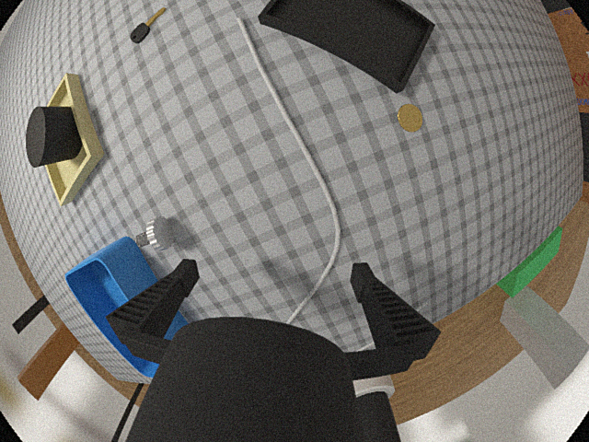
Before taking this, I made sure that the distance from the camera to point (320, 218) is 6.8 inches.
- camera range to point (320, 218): 6.8 inches
